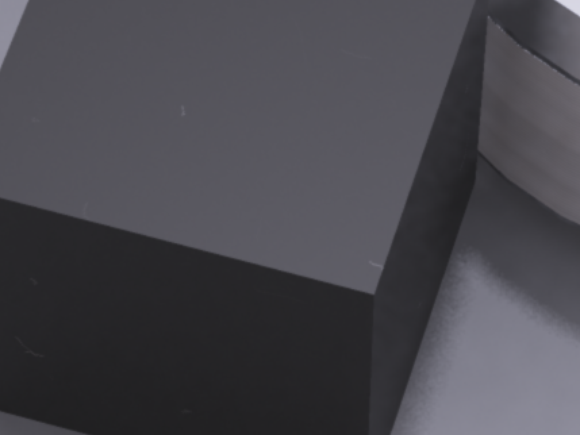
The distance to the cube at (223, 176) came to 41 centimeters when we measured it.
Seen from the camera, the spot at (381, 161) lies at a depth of 41.1 centimeters.
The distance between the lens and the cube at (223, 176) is 41 centimeters.
